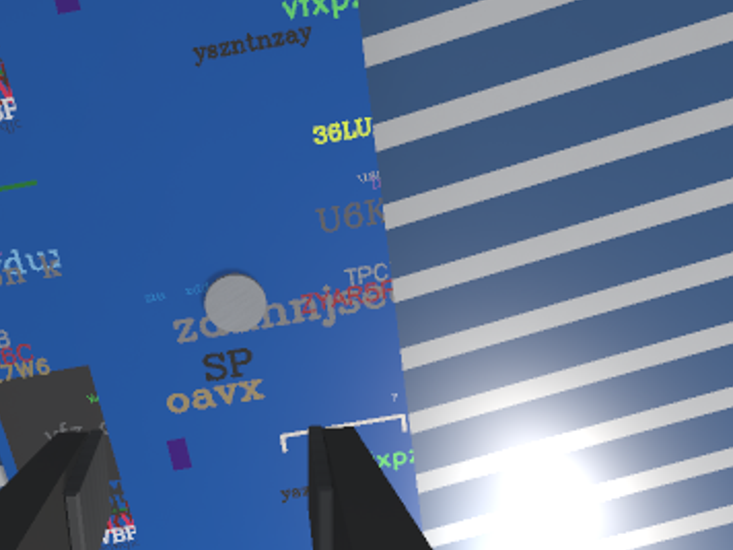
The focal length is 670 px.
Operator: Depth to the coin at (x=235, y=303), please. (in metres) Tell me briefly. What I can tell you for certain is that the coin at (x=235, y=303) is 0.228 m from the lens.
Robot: From what you told me, 0.228 m.
